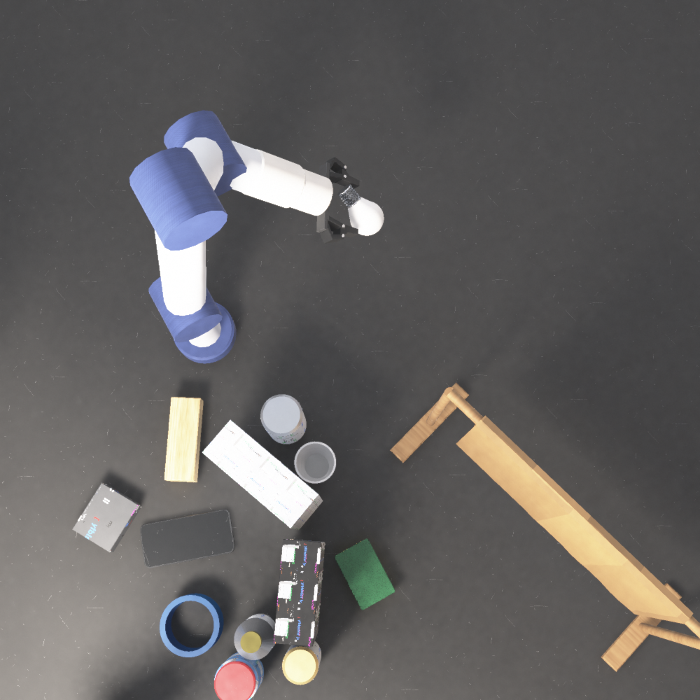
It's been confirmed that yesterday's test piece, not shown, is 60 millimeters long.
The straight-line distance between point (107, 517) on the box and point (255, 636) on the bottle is 327 millimeters.
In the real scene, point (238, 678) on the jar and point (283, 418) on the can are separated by 387 millimeters, point to point.
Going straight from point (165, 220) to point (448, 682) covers 877 millimeters.
